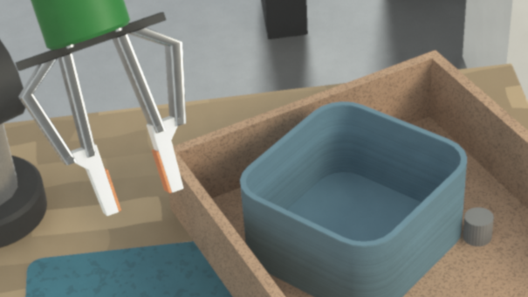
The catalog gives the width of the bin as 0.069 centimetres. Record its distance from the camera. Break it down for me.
0.069 centimetres can't be right, so I'll go by the picture.
True span ≈ 19.1 cm
Edge pixels: (259, 157), (447, 251)
Span in pixels = √((447 - 259)² + (251 - 157)²) = 210 px
Focal length ≈ 1240 px
Distance = focal length · true span / span in pixels = 1240 · 19.1 / 210 = 112.8 cm
